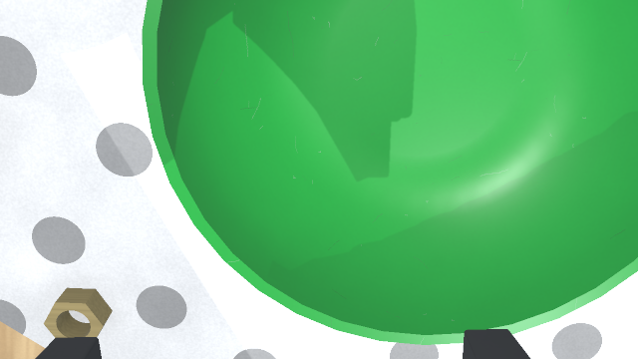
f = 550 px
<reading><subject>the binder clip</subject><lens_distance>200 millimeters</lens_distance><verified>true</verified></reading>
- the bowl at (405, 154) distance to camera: 155 millimeters
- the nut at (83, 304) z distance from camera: 169 millimeters
